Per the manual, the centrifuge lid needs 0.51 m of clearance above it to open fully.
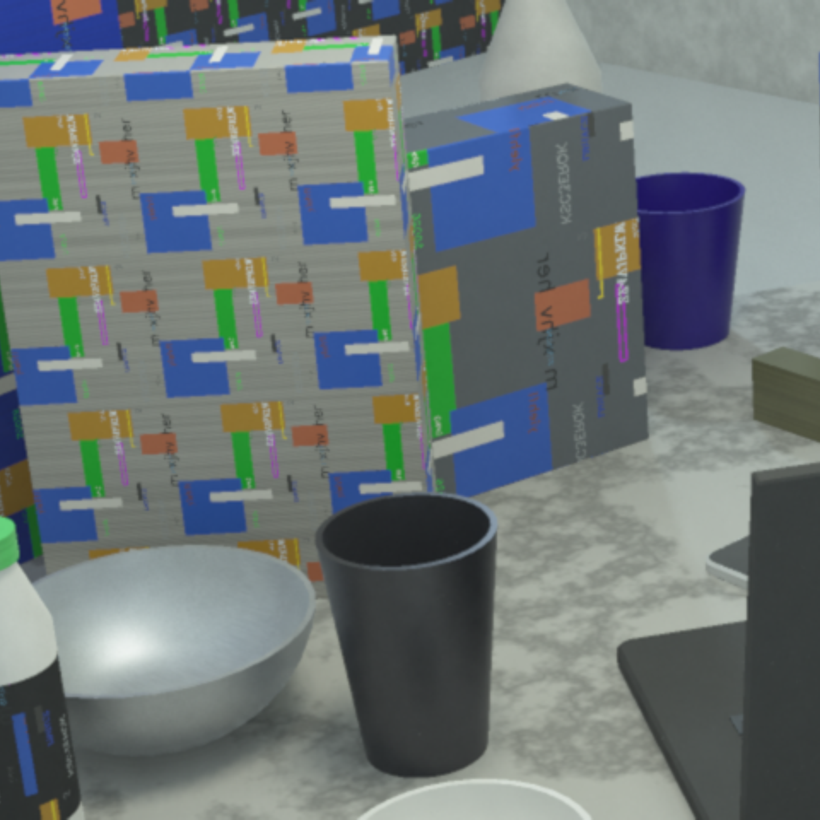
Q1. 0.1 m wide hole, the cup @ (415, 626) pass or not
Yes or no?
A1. Yes

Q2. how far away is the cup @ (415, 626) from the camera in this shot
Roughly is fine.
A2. 1 m

